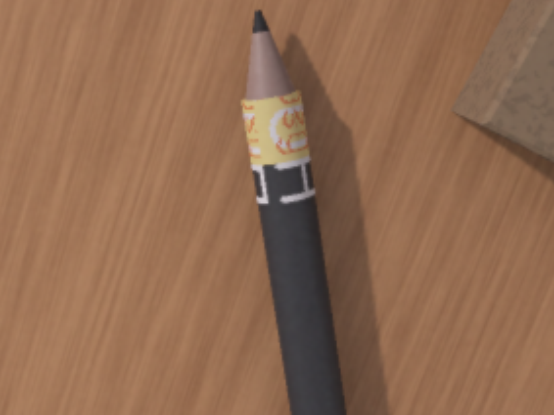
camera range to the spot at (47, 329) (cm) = 18.7
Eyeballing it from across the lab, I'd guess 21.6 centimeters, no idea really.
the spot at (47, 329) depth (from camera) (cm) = 18.7
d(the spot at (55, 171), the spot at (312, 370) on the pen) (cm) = 5.9
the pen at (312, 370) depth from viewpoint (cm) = 18
